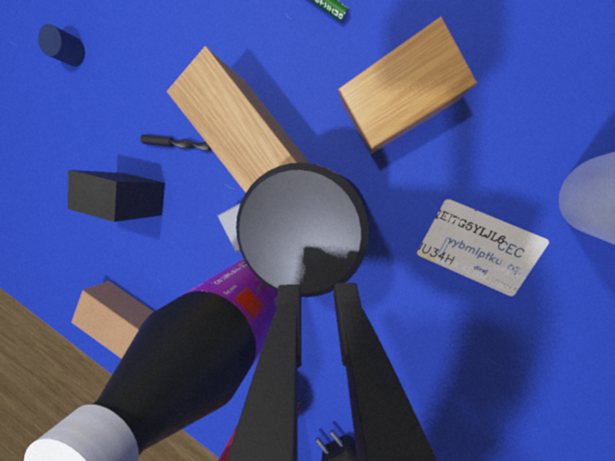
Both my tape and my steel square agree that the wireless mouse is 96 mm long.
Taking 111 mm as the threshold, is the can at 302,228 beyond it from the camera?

Yes.

